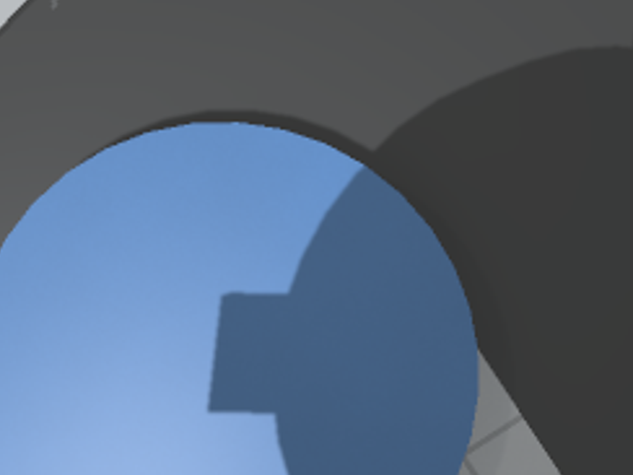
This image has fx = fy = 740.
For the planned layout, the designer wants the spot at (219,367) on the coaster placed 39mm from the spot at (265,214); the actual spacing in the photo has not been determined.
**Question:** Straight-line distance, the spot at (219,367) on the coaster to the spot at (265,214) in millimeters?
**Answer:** 27mm

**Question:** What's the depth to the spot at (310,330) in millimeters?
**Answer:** 124mm

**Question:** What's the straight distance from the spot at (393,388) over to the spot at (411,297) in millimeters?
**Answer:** 16mm

